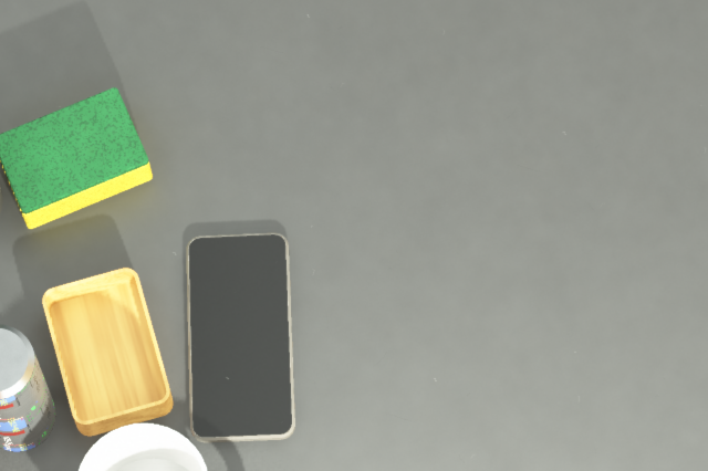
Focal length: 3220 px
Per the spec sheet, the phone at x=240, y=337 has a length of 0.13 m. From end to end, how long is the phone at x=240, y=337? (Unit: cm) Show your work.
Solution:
Actual size ≈ 13.0 cm (given)
No estimate is needed, so the answer is 13.0 cm.
